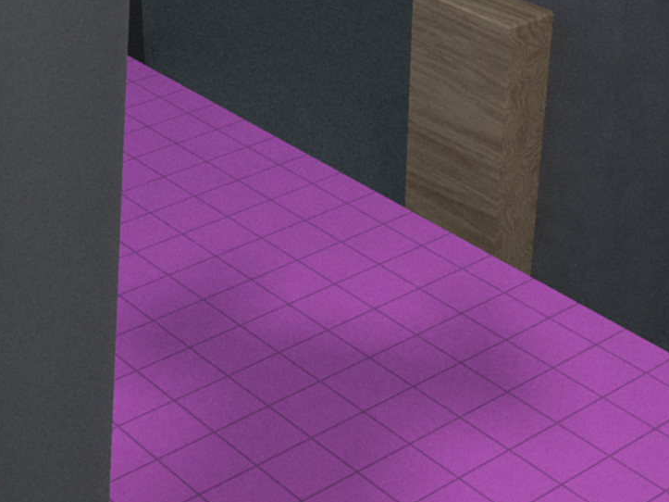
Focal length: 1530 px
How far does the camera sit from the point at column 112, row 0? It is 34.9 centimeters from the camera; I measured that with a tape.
34.9 centimeters
